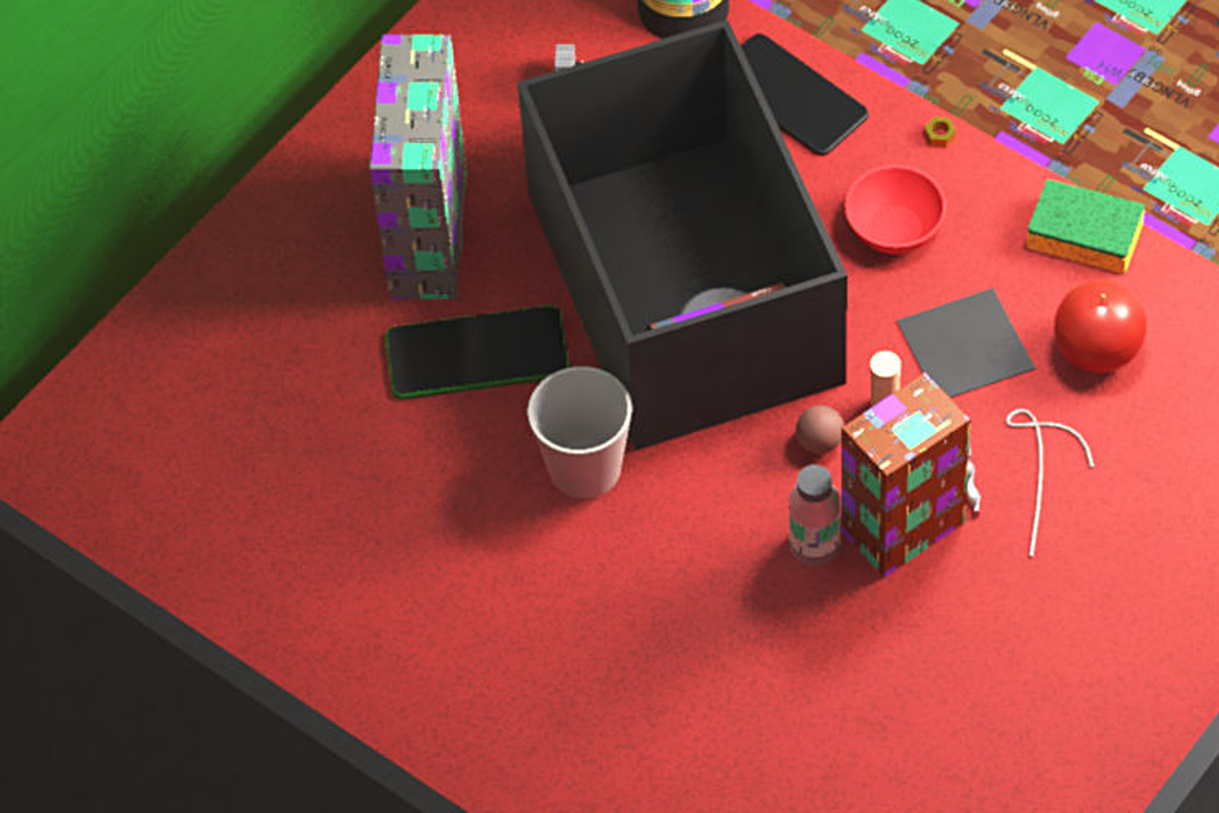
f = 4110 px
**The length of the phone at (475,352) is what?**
0.16 metres

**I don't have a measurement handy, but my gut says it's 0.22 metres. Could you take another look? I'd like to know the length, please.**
0.16 metres

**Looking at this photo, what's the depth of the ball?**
3.6 metres

